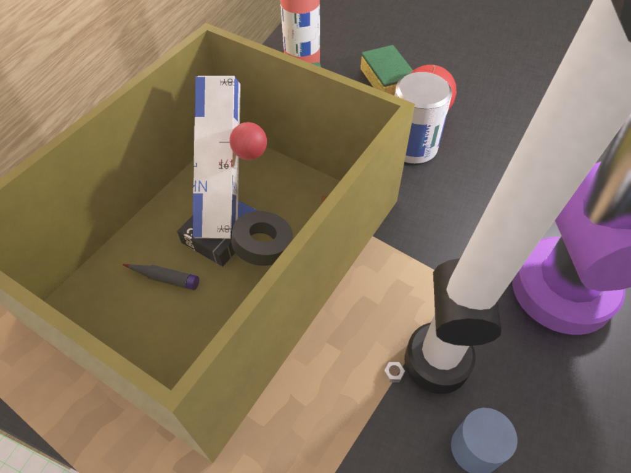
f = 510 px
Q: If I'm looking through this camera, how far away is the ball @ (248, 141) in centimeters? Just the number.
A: 57
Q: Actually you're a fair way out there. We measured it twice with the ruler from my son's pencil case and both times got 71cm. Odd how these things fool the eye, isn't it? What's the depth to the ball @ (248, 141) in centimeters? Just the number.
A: 71
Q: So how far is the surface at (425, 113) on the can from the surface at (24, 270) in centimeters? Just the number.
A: 64.3
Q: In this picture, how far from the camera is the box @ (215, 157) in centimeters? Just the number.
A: 74.8
